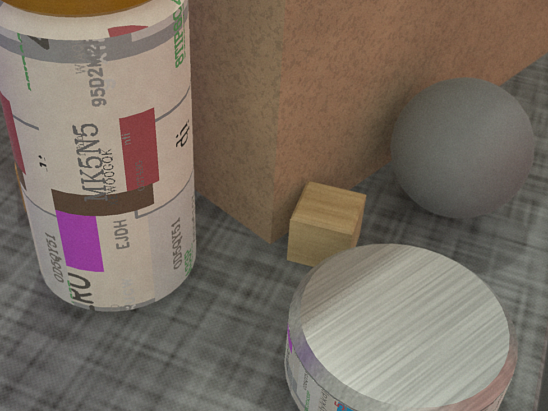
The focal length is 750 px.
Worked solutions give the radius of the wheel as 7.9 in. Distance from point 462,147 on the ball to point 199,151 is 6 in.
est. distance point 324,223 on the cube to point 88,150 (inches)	5.6
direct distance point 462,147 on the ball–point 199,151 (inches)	6
